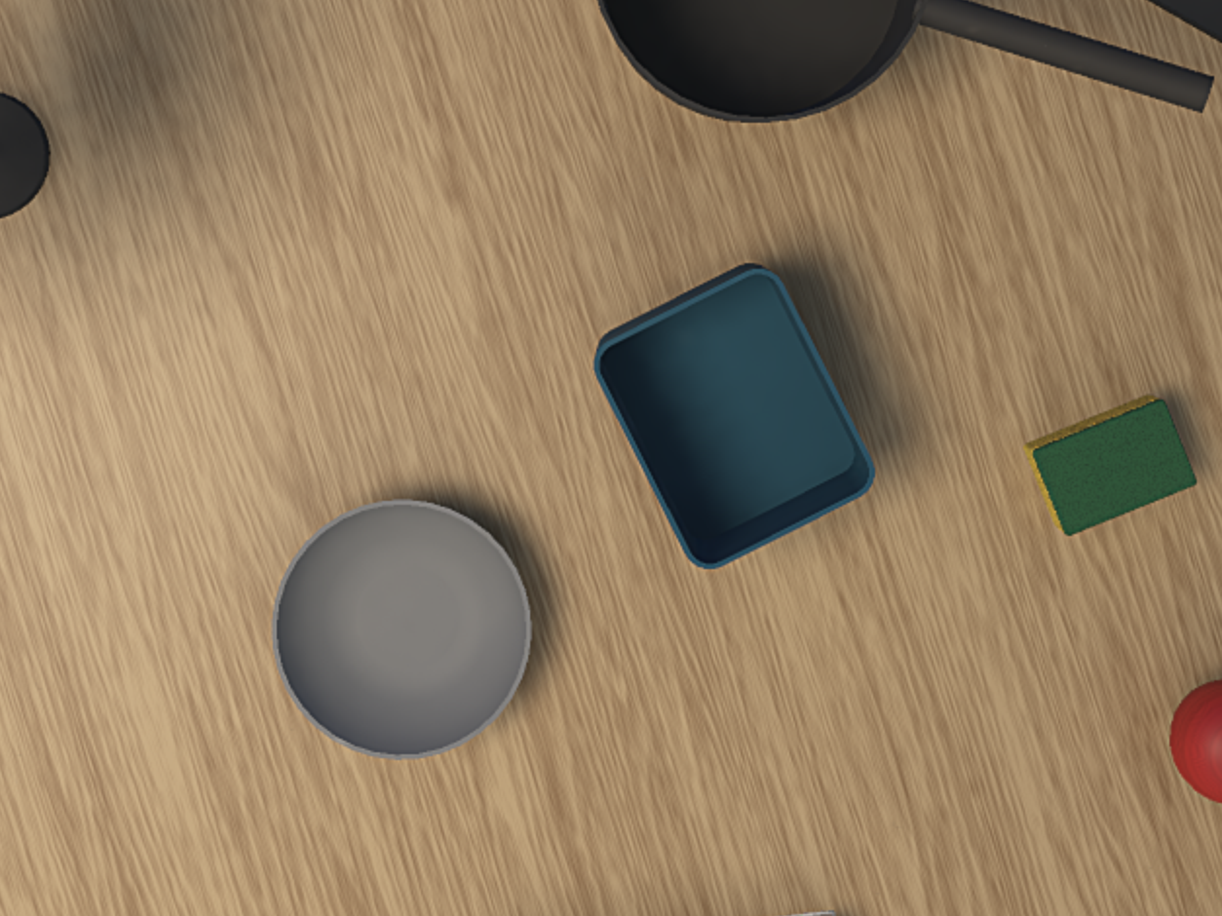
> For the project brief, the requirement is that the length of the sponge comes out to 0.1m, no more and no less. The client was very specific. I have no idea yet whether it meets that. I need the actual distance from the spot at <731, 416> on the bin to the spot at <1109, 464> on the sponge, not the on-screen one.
My estimate is 0.23m.
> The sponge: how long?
I make the sponge about 0.09m.
